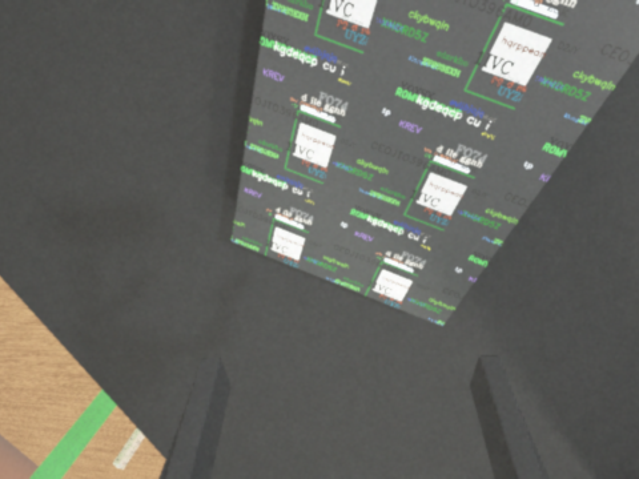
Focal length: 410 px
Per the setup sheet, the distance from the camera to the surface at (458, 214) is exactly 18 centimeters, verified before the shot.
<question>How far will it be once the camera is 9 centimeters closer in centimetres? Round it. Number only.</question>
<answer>9</answer>
